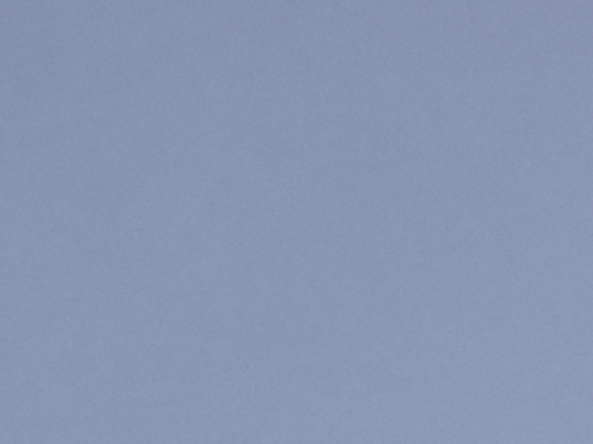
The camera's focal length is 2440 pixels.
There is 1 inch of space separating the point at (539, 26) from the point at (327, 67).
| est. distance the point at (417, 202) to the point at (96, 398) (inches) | 1.7 |
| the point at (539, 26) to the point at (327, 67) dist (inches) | 1 |
